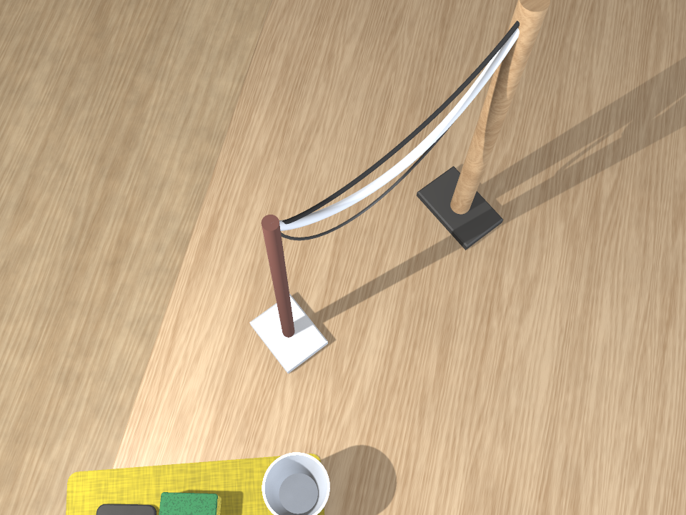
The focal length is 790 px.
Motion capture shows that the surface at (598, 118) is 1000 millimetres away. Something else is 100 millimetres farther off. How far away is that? 1100 millimetres
